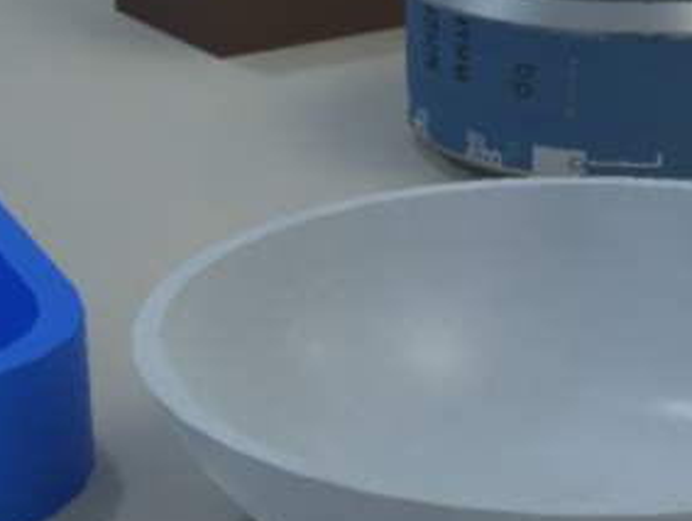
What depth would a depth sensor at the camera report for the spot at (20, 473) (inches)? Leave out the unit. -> 13.1
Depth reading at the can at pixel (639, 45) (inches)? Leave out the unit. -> 17.3
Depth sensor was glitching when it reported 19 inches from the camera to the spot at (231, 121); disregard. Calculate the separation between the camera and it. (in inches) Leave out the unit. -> 19.7
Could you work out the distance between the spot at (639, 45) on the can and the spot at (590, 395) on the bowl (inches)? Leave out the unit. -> 4
